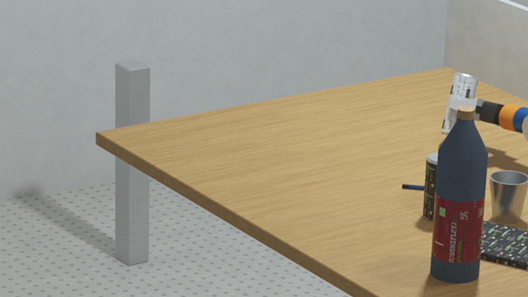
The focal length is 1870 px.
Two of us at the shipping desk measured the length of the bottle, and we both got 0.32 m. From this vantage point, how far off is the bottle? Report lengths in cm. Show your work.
Physical span = 32.0 cm (as stated)
Edges: (453, 283), (466, 105)
Span in the image = sqrt((466 - 453)^2 + (283 - 105)^2) = 178 px
Distance = focal length * physical span / span in the image = 1870 * 32.0 / 178 = 336.2 cm
